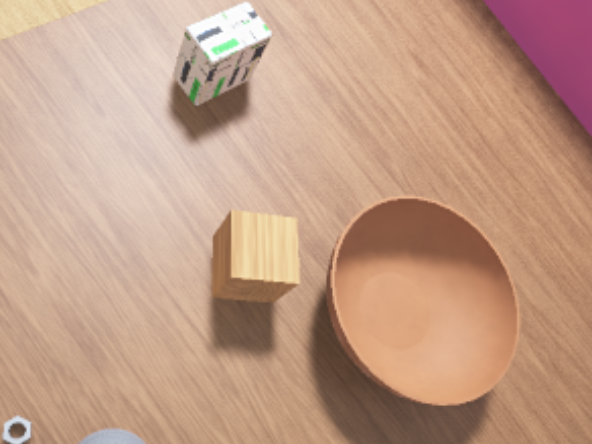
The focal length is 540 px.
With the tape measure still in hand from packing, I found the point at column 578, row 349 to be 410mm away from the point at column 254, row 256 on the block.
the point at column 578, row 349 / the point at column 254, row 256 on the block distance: 410mm
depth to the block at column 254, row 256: 447mm
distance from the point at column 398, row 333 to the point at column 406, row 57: 348mm
